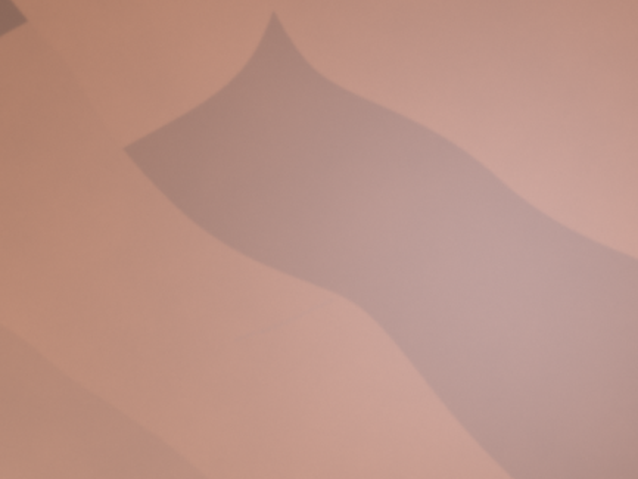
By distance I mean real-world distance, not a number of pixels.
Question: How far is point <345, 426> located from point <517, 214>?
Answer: 6.3 cm

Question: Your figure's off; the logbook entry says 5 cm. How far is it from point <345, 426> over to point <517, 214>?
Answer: 5 cm

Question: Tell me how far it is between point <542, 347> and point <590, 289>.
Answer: 1.4 cm

